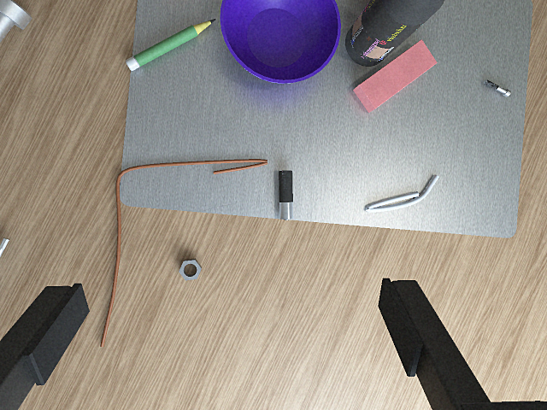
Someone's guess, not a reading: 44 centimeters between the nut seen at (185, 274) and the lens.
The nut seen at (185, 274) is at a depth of 35.6 centimeters.
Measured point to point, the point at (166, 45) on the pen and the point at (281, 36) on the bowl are 11.8 centimeters apart.
